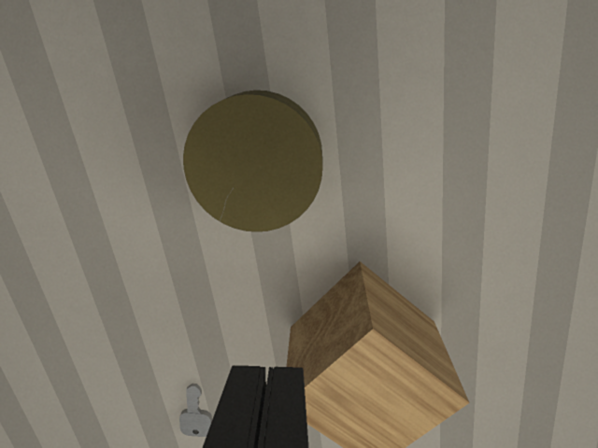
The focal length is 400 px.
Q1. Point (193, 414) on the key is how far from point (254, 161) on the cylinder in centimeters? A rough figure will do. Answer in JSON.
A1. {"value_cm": 17}

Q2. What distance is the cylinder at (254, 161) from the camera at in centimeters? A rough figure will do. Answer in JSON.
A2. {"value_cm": 16}

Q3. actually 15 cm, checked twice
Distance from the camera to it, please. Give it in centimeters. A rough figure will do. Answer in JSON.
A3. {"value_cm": 15}

